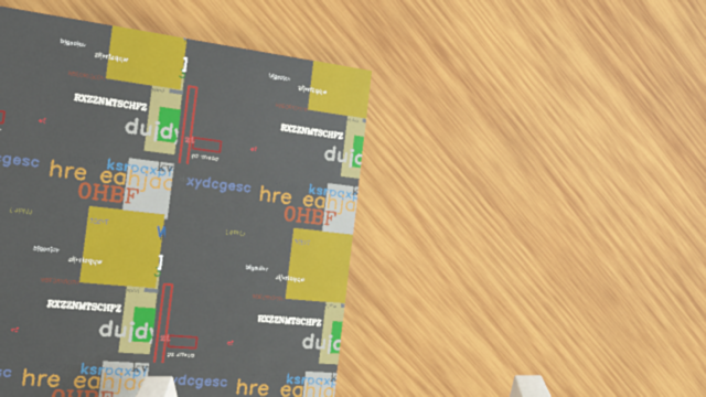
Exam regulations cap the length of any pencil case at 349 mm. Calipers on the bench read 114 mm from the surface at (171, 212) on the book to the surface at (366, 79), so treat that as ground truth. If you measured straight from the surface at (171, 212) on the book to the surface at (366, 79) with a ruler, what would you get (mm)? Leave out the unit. 114
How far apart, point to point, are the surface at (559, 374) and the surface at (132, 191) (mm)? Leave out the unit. 249
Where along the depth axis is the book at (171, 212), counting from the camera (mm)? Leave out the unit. 253
